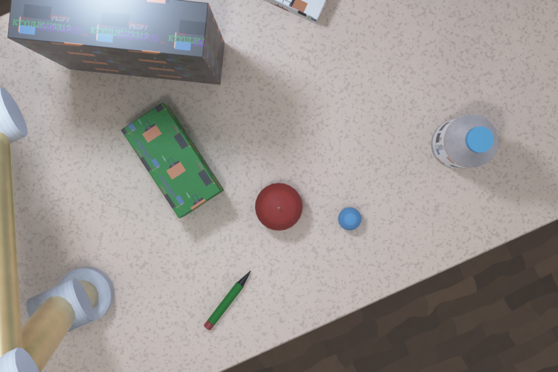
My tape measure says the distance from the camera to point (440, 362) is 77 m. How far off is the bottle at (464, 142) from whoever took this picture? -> Maybe 43.5 inches.
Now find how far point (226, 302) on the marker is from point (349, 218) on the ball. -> Somewhere around 7.7 inches.
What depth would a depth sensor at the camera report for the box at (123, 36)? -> Looks like 37.7 inches.
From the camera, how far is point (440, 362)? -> About 77.4 inches, going by the photo. Is 77 m a typo?
